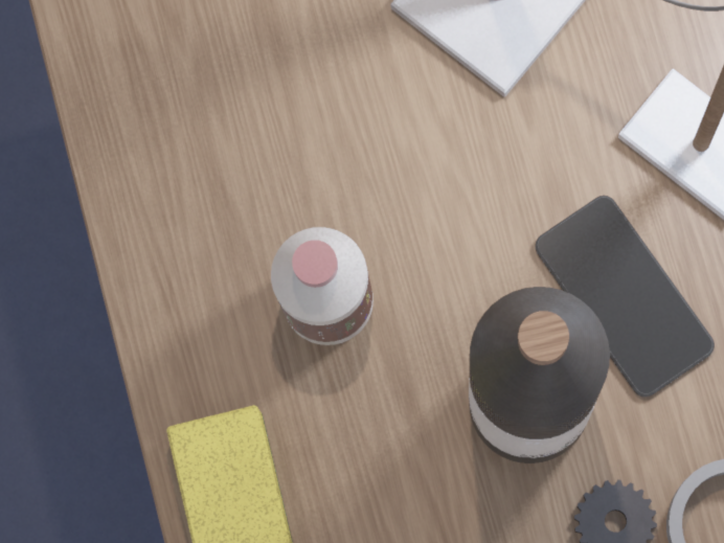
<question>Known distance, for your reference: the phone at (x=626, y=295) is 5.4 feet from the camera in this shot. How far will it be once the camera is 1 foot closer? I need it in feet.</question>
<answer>4.4 feet</answer>
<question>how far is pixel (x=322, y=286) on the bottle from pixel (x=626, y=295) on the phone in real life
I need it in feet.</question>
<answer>0.8 feet</answer>
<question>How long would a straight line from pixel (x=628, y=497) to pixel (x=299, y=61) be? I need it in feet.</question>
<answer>1.3 feet</answer>
